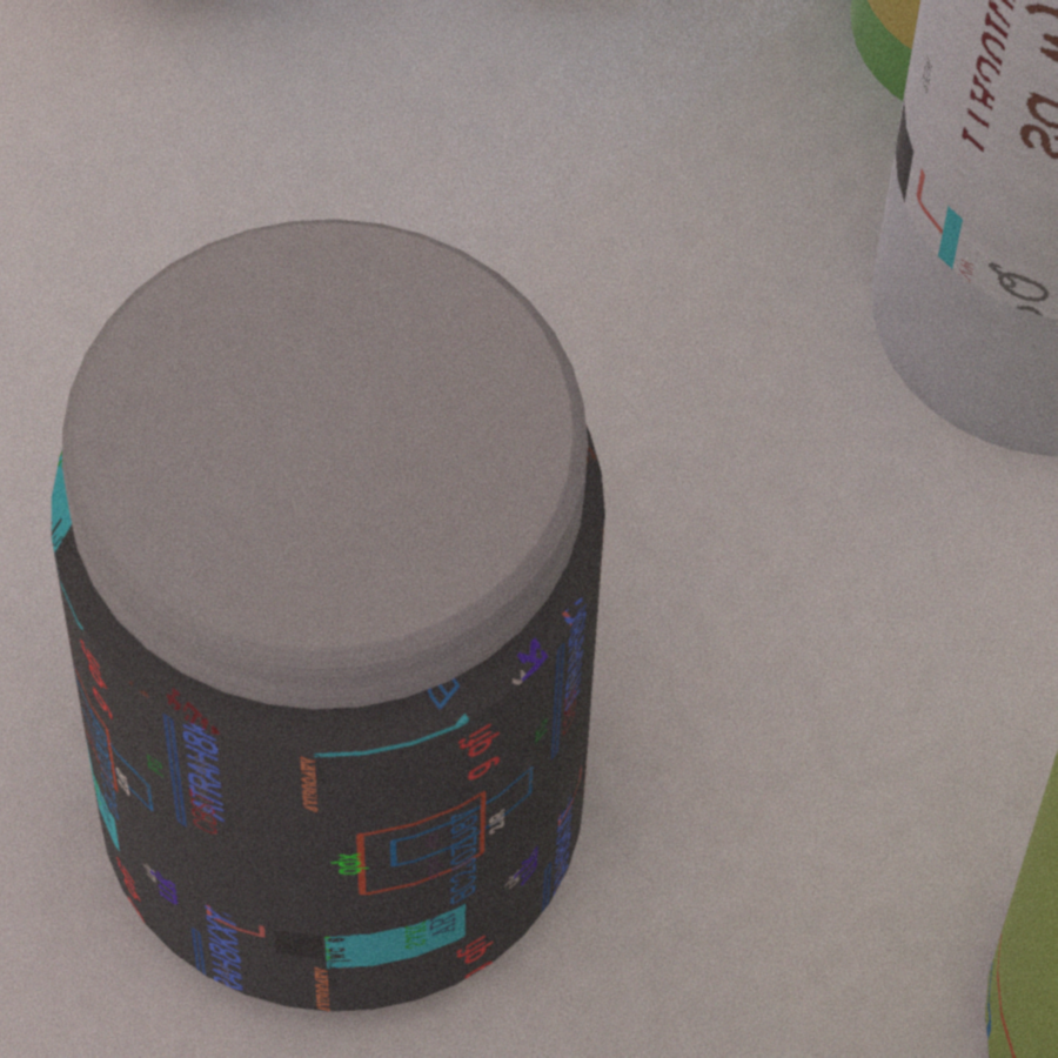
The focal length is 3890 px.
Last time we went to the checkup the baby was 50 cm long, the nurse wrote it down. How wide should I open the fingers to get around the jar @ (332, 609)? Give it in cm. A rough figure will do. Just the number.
7
